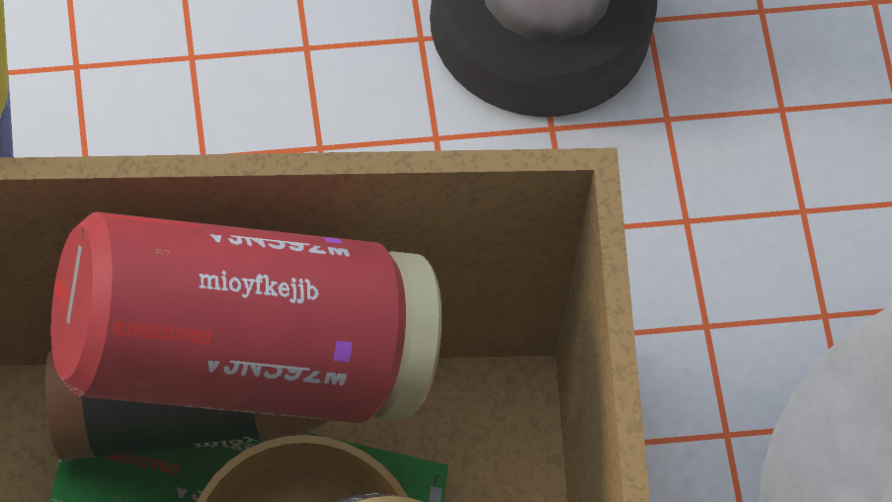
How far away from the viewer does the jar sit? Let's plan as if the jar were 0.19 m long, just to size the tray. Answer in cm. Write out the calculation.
True size: about 15.4 cm
Edges: (52, 300), (440, 337)
Size in pixels = sqrt((440 - 52)^2 + (337 - 300)^2) = 390 px
Focal length: about 3790 px
Depth = focal length * true size / size in pixels = 3790 * 15.4 / 390 = 149.7 cm
